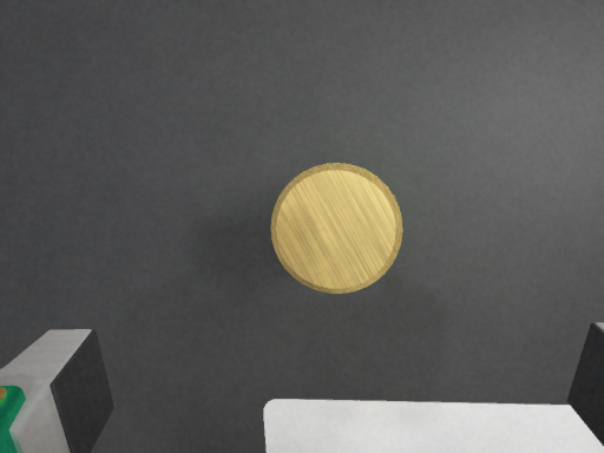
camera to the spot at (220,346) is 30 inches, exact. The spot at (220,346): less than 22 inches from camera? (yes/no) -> no
